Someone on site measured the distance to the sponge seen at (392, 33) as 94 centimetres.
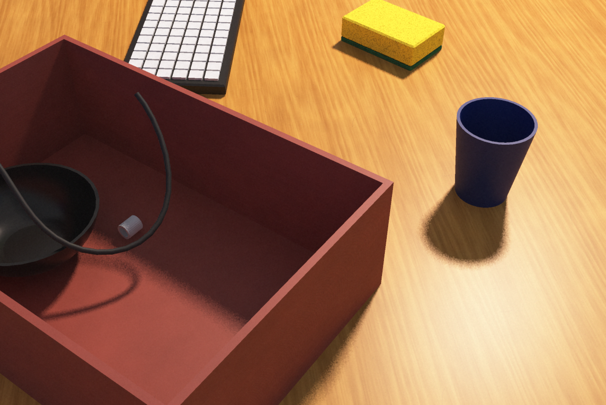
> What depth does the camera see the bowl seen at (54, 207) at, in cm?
Approx. 72.8 centimetres
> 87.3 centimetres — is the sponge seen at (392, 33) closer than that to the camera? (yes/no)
No
